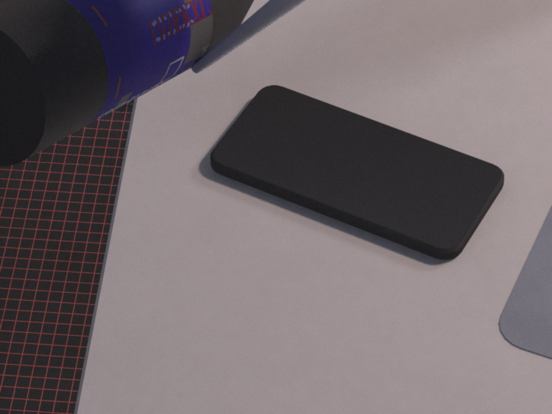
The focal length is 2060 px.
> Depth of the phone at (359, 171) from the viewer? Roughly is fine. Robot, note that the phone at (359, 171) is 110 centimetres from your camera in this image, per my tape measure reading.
110 centimetres.
